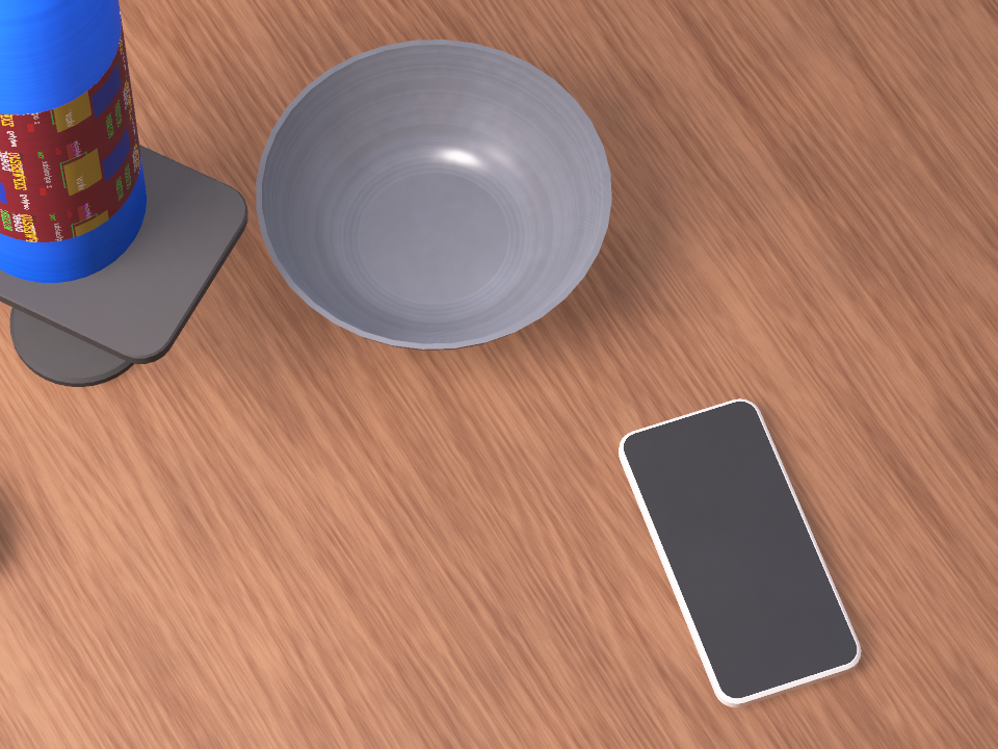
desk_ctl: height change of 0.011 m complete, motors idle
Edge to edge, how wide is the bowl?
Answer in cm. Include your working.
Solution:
Distance from the camera ≈ 192.8 cm
Endpoints: (256, 195), (610, 195)
Apparent size = 610 − 256 = 354 px
Focal length ≈ 3880 px
Real size = distance from the camera × apparent size ÷ focal length = 192.8 × 354 ÷ 3880 = 17.6 cm
